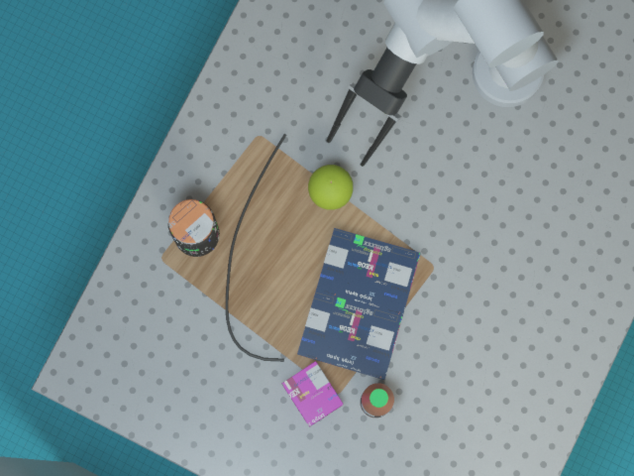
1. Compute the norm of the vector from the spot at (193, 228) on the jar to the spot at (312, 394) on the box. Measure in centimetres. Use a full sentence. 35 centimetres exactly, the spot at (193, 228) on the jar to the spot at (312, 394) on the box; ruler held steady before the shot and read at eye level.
In the real scene, the spot at (193, 228) on the jar and the spot at (312, 394) on the box are separated by 35 centimetres, point to point.
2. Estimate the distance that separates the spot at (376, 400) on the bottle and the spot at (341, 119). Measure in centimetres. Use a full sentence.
In the real scene, the spot at (376, 400) on the bottle and the spot at (341, 119) are separated by 48 centimetres, point to point.
